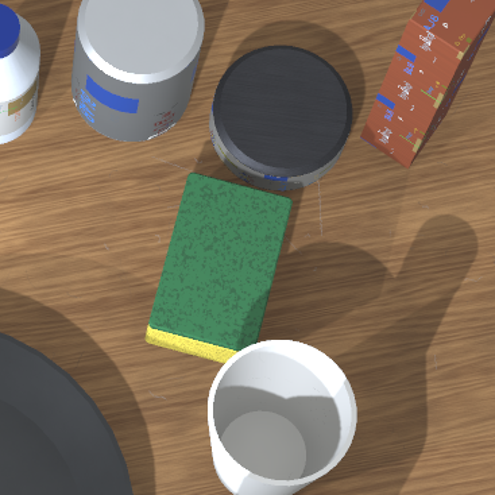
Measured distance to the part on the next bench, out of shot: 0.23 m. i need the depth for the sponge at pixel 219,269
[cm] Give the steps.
Actual span: about 6.4 cm
Opposite edges: (166, 256), (271, 284)
Span in pixels = sqrt((271 - 166)^2 + (284 - 256)^2) = 109 px
Focal length: about 2660 px
Distance from the camera = focal length * actual span / span in pixels = 2660 * 6.4 / 109 = 156.2 cm
